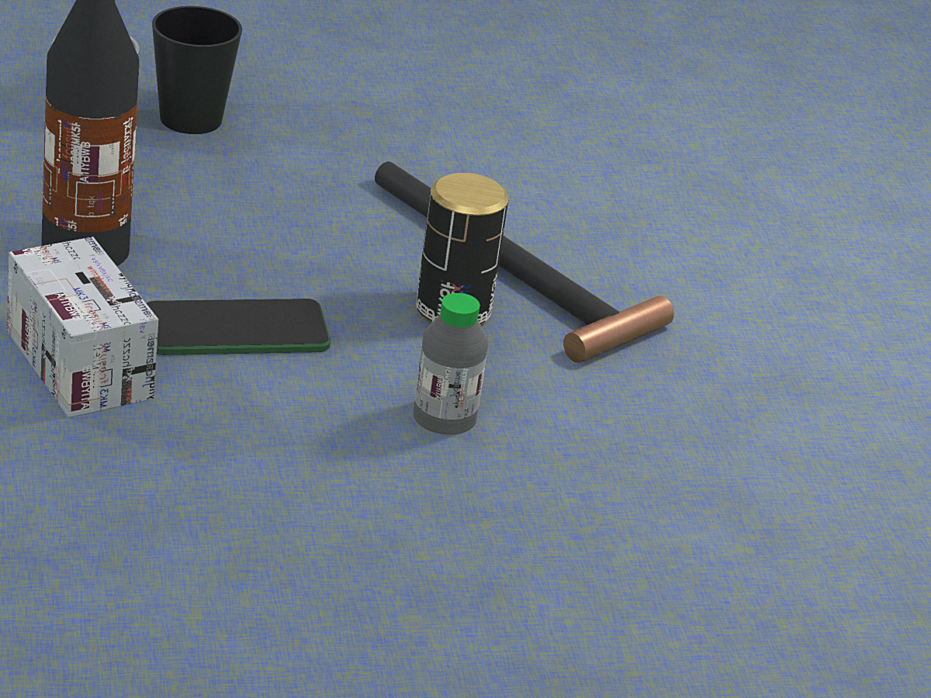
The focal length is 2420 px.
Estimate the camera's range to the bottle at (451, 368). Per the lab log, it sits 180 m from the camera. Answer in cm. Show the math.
180 m can't be right, so I'll go by the picture.
True size ≈ 11.7 cm
Endpoints: (442, 434), (462, 293)
Apparent size = √((462 - 442)² + (434 - 293)²) = 142 px
Depth = focal length · true size / apparent size = 2420 · 11.7 / 142 = 199.4 cm
